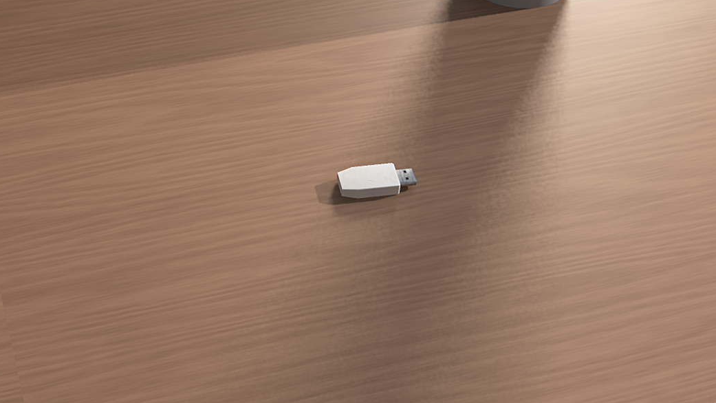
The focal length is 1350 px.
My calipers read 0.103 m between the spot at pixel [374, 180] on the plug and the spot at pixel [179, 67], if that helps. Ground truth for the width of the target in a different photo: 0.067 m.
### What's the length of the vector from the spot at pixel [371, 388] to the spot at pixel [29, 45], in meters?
0.219 m

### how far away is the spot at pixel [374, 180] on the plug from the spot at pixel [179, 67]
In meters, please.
I get 0.103 m.

